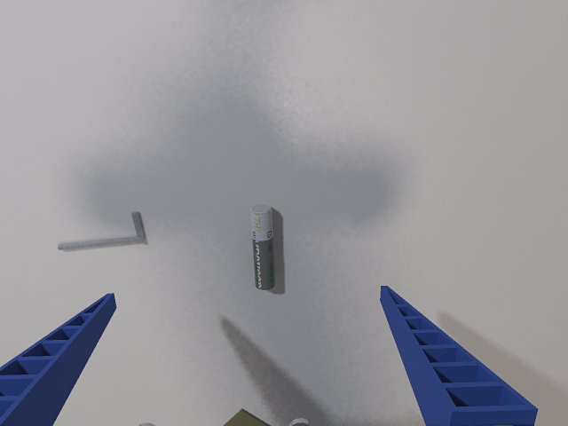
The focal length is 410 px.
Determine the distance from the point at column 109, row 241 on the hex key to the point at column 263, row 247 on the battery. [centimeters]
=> about 7.8 centimetres
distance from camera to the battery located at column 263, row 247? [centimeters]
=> about 20.5 centimetres
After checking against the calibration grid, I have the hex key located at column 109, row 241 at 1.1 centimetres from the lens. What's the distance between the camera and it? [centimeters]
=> 1.1 centimetres can't be right. It looks like about 20.8 centimetres.
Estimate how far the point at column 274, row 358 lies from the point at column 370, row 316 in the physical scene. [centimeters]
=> about 6.2 centimetres
